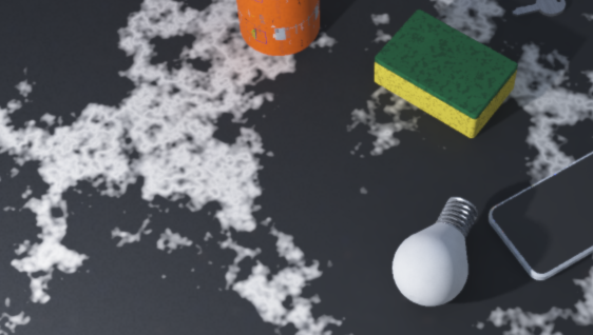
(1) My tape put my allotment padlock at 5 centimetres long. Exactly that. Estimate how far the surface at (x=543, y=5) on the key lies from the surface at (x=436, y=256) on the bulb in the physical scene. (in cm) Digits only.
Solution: 29.6
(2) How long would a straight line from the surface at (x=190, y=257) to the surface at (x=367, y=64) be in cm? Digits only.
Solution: 23
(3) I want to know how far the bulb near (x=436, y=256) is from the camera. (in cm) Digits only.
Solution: 86.6
